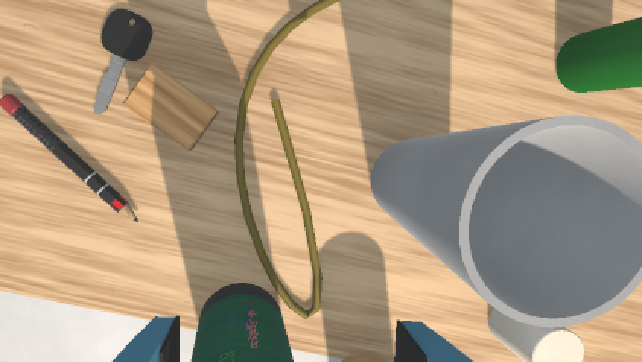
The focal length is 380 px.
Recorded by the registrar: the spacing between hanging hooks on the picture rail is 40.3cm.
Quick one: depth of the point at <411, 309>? approx. 24.8cm
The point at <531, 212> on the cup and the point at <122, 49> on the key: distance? approx. 21.1cm
